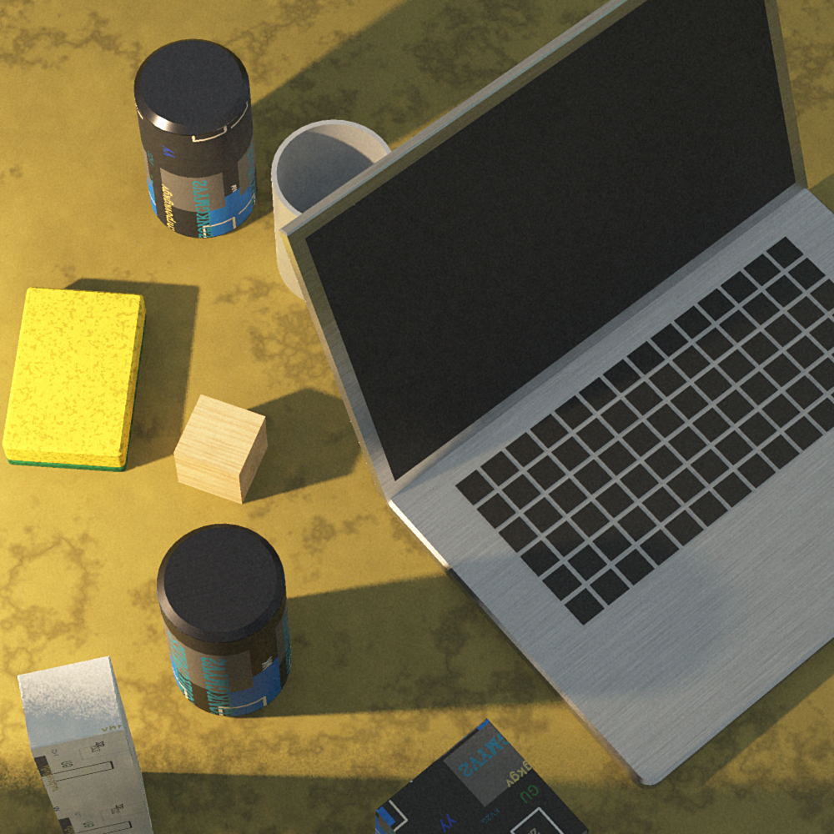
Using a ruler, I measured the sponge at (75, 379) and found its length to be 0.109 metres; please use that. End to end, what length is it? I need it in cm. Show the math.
Physical size = 10.9 cm (given)
Answer: 10.9 cm
